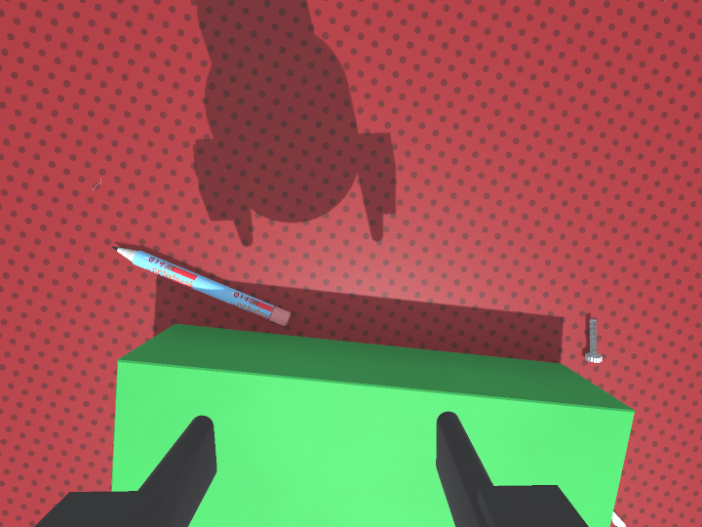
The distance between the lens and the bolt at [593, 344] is 0.235 m.
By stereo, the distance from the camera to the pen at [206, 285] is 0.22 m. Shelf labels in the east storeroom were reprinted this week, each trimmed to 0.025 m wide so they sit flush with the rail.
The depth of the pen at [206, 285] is 0.22 m.
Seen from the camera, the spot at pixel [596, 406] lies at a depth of 0.181 m.
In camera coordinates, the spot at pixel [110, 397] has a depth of 0.235 m.
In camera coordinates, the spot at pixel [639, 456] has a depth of 0.252 m.
